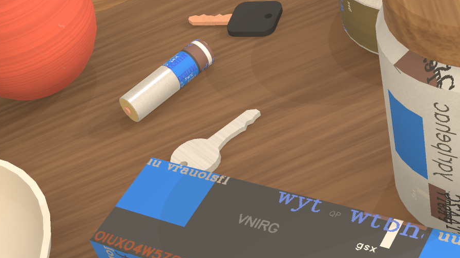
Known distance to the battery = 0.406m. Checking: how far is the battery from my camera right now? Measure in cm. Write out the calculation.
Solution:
Distance from the camera ~ 40.6 cm (your figure)
No estimate is needed, so the answer is 40.6 cm.
